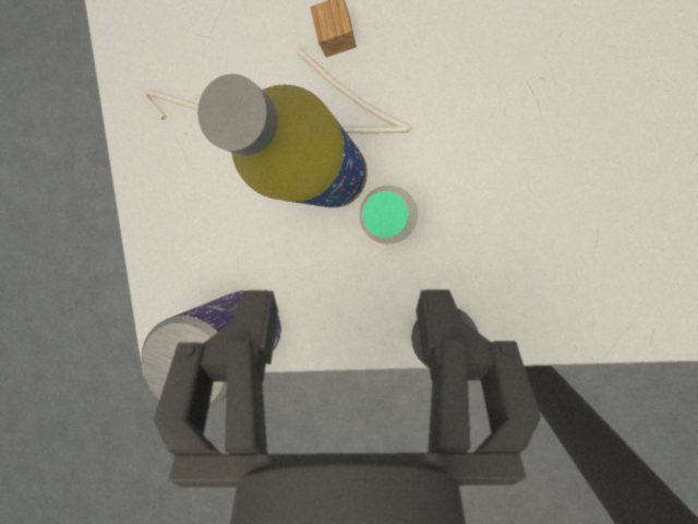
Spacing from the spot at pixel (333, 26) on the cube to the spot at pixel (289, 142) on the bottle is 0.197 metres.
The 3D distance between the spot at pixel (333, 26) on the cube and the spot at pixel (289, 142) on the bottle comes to 0.197 metres.
